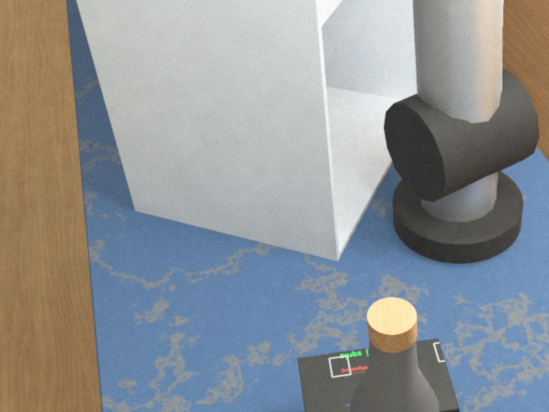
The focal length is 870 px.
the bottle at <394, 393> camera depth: 55.6 cm
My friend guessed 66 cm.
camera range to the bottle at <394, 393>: 55.6 cm
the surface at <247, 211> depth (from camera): 90.9 cm
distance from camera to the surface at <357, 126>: 105.9 cm
